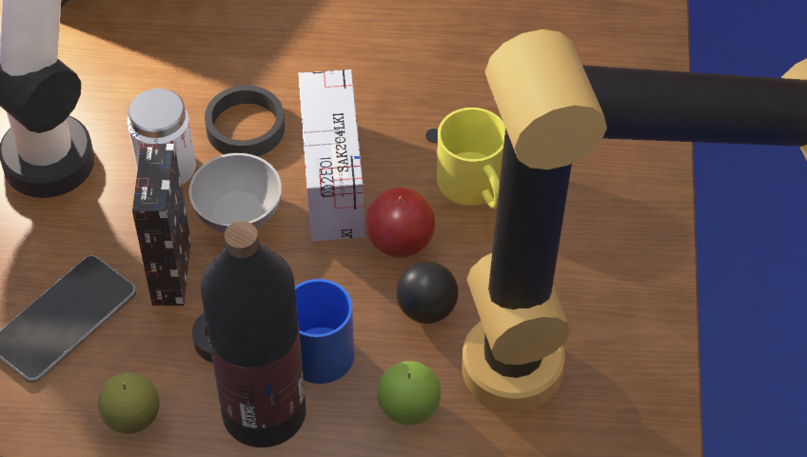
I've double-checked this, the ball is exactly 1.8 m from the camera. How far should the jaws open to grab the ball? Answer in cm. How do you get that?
Distance ≈ 180.0 cm, as given
Endpoints: (405, 314), (449, 270)
Span in pixels = sqrt((449 - 405)^2 + (314 - 270)^2) = 62 px
Focal length ≈ 1740 px
Physical span = distance * span in pixels / focal length = 180.0 * 62 / 1740 = 6.4 cm
